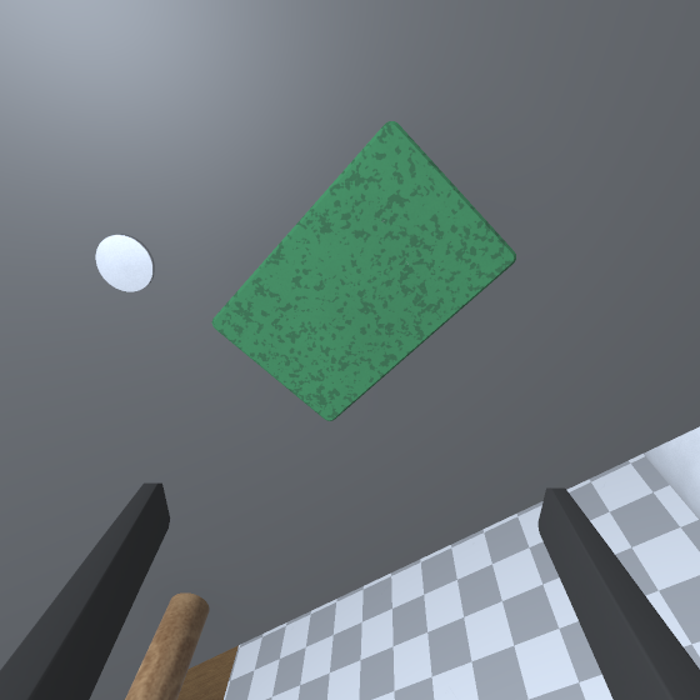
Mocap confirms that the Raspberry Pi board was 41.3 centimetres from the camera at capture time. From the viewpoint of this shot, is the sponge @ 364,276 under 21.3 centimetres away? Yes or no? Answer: yes
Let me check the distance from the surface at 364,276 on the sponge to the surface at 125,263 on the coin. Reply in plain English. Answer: It's about 11.3 centimetres.
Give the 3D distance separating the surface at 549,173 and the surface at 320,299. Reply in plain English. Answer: Somewhere around 10.2 centimetres.
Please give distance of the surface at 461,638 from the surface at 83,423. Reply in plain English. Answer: Approximately 57 centimetres.
